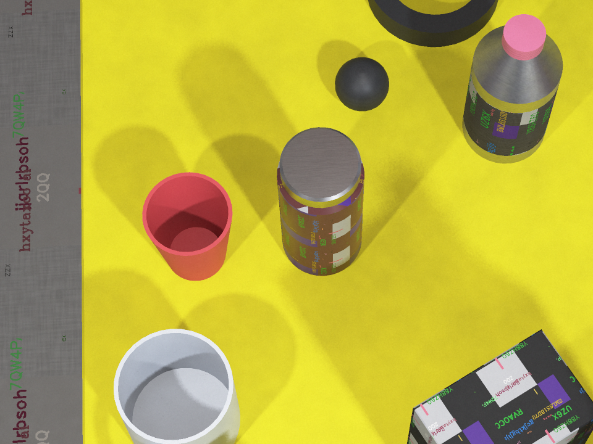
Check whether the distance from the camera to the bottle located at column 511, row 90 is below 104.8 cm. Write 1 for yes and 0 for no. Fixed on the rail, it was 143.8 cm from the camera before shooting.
0
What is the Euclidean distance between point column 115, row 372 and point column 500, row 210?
39.6 cm.
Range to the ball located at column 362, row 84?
154.7 cm.
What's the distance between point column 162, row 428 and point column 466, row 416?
33.6 cm.
